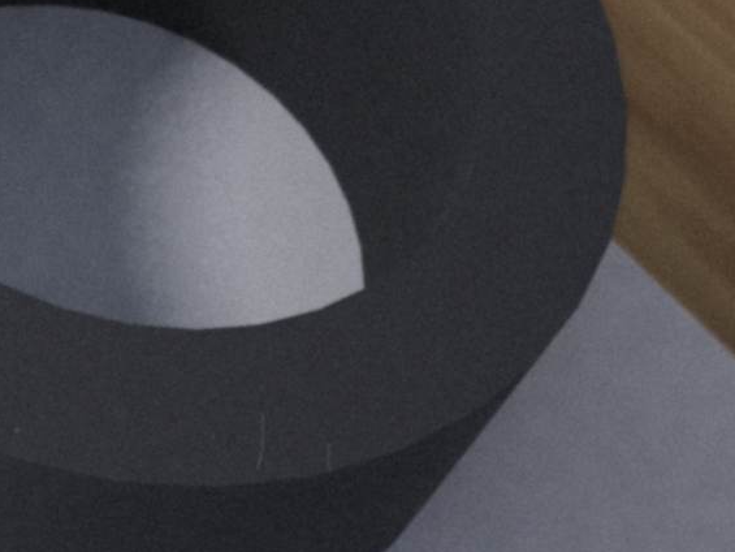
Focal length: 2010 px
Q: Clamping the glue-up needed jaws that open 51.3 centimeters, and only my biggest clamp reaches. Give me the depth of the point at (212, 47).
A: 27.6 centimeters
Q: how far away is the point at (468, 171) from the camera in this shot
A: 22 centimeters
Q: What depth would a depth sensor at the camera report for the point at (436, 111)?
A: 24.1 centimeters
